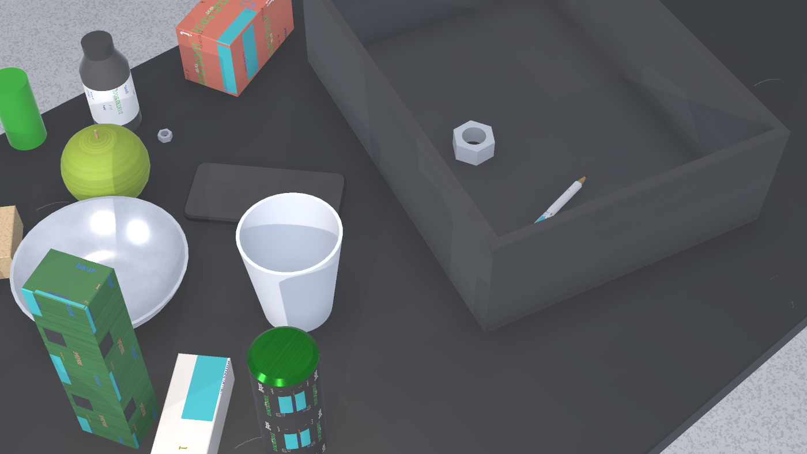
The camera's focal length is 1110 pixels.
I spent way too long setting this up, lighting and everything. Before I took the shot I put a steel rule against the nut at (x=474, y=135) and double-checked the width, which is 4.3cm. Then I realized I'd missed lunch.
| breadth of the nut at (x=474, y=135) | 4.3cm |
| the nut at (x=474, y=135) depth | 119.6cm |
